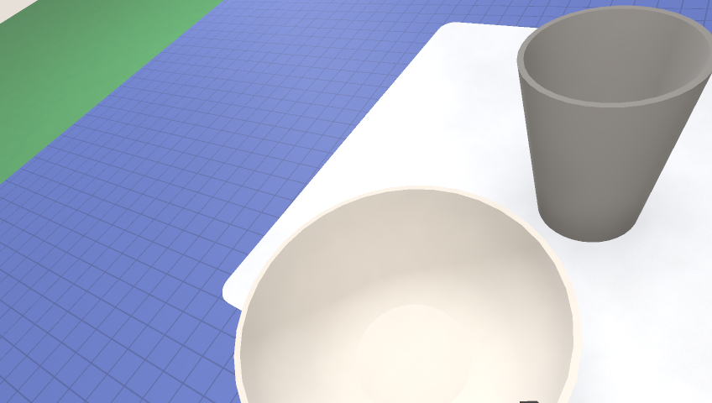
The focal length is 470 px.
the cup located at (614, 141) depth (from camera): 8 in
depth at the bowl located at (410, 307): 10.5 in
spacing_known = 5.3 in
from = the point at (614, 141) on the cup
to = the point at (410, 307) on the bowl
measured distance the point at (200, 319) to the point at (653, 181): 10.8 in
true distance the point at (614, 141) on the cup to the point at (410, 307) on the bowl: 5.3 in
